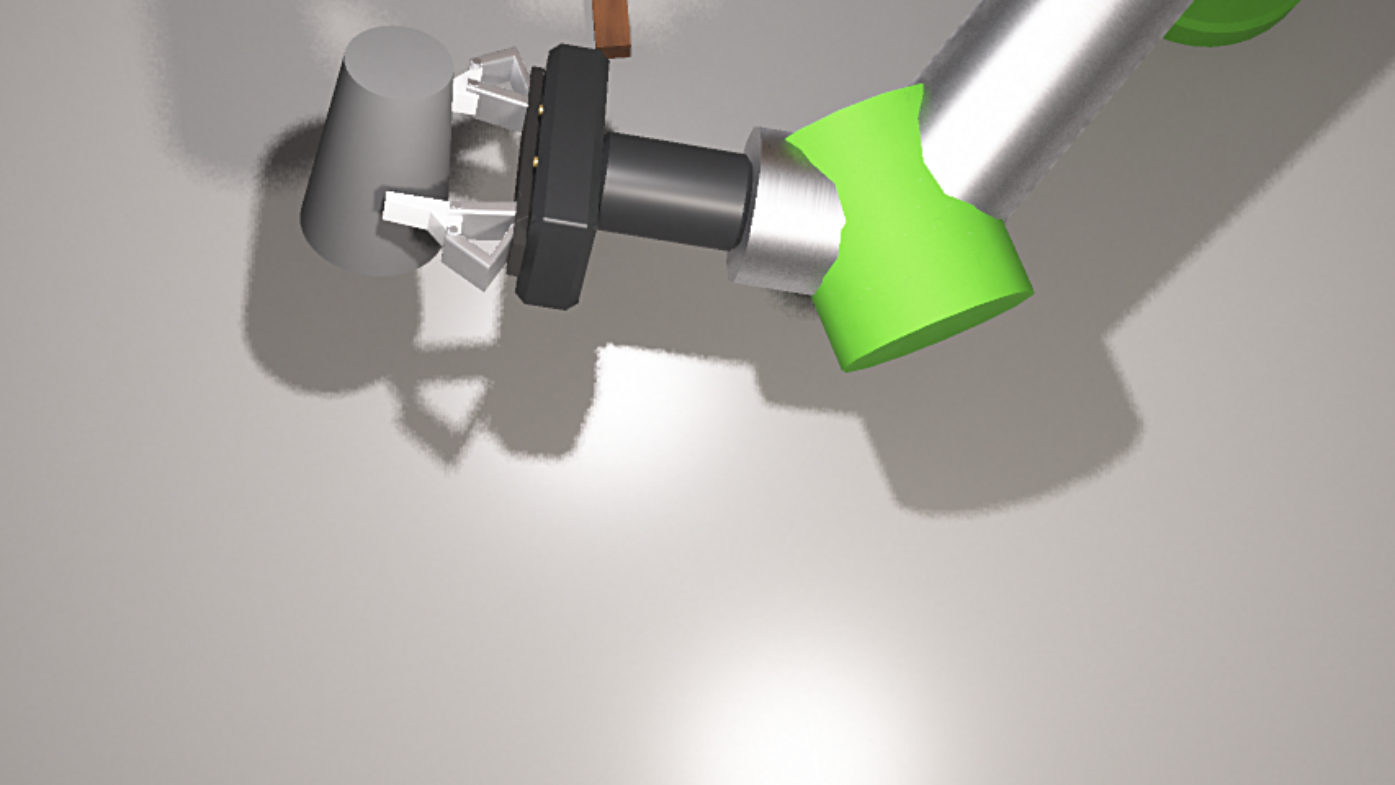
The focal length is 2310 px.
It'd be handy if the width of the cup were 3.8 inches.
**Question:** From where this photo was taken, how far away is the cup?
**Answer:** 39.4 inches

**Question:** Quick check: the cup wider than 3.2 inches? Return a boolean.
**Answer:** false

